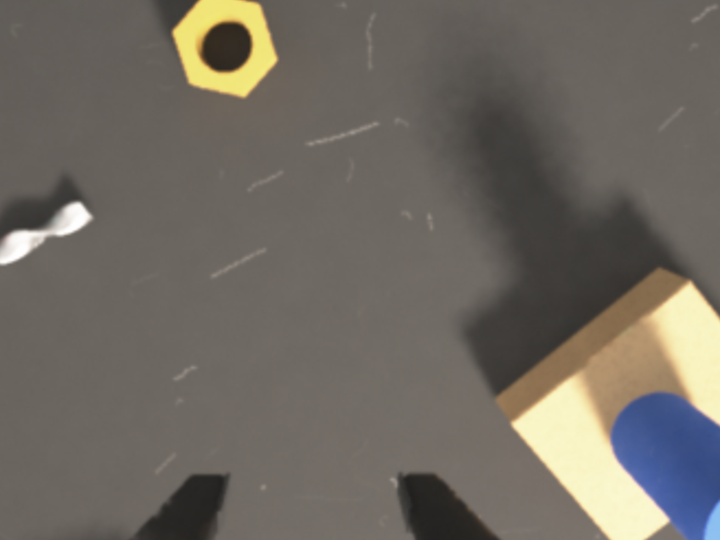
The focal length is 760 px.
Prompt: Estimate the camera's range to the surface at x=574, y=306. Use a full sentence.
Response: The camera sees the surface at x=574, y=306 at a depth of 25 cm.

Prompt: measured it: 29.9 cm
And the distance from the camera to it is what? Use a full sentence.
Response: The depth at the surface at x=574, y=306 is 29.9 cm.

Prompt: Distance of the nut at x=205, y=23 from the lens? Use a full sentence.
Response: The camera sees the nut at x=205, y=23 at a depth of 25.7 cm.

